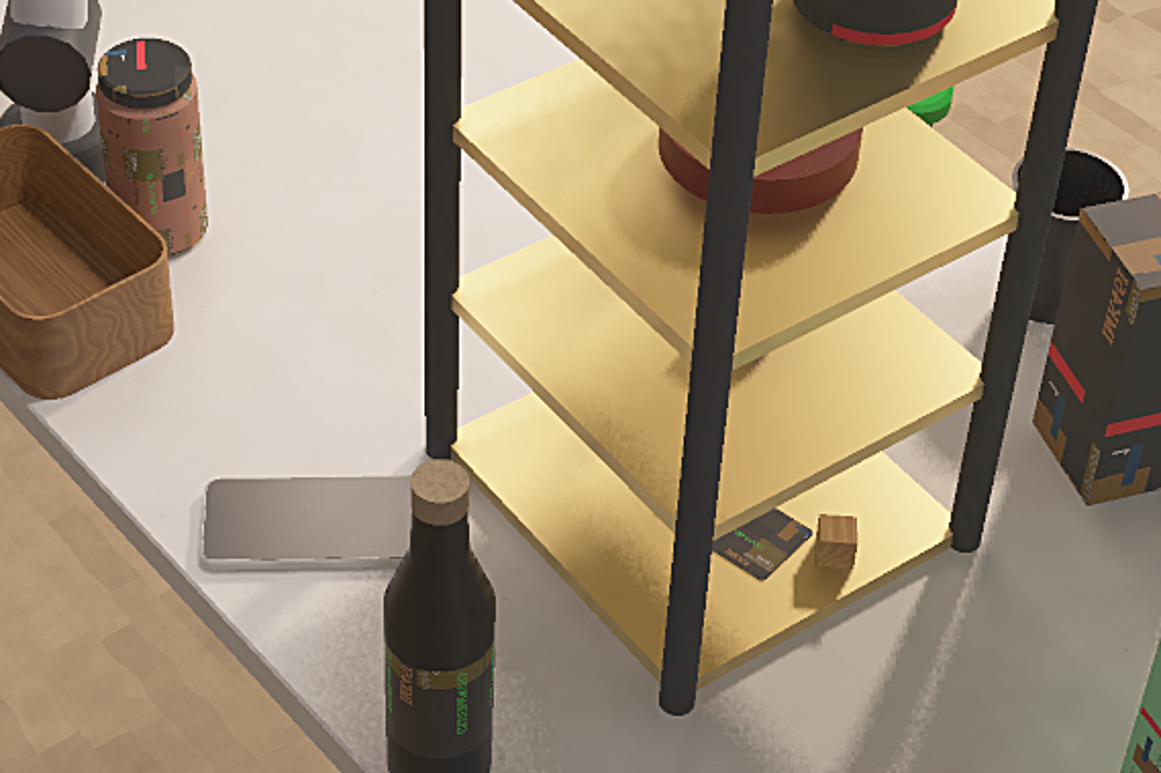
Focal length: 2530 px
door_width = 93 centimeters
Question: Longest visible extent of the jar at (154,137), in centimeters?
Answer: about 13 centimeters

